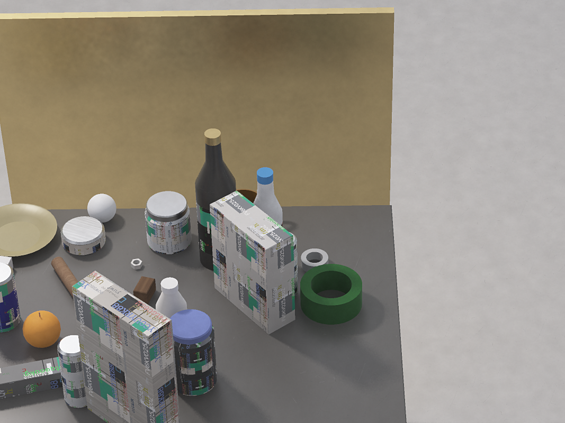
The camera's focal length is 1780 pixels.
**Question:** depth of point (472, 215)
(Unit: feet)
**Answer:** 16

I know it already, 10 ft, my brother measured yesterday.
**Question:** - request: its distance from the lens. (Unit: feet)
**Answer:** 10

